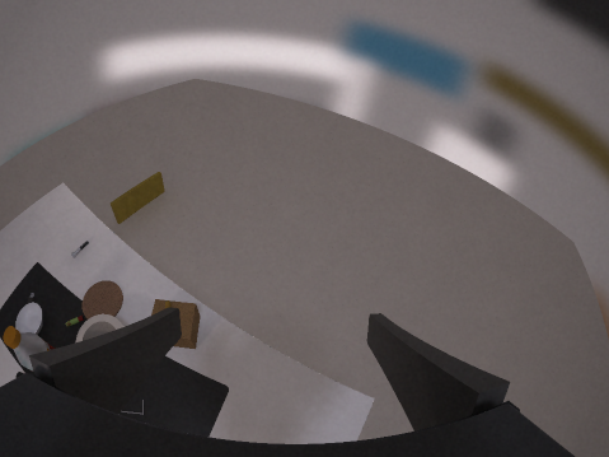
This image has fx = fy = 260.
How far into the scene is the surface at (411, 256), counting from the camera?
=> Roughly 1.99 m from the viewpoint.
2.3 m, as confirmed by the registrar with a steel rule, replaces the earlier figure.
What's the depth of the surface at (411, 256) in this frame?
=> 2.3 m, as you mentioned.
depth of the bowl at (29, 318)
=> The depth is 0.346 m.
